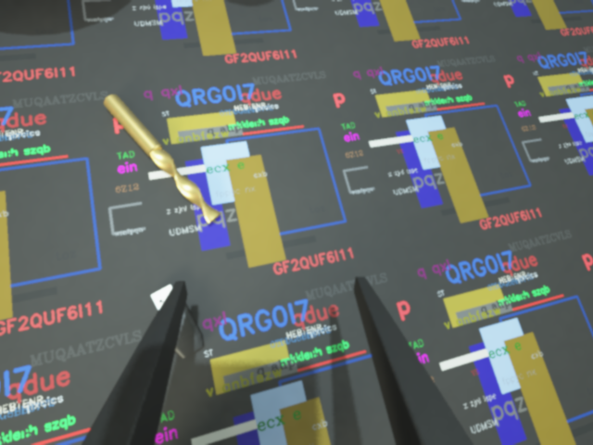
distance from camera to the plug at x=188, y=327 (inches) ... 7.2
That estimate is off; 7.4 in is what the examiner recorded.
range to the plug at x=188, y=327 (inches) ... 7.4
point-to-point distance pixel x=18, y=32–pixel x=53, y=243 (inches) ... 5.9
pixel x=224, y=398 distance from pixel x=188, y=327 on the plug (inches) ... 1.8
